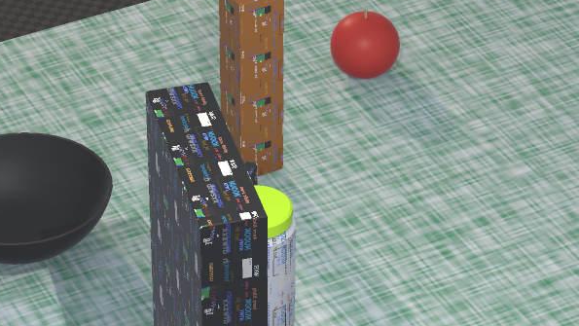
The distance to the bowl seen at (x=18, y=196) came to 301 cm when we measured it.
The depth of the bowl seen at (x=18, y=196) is 301 cm.
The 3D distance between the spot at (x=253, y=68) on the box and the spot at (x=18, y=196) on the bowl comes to 33 cm.
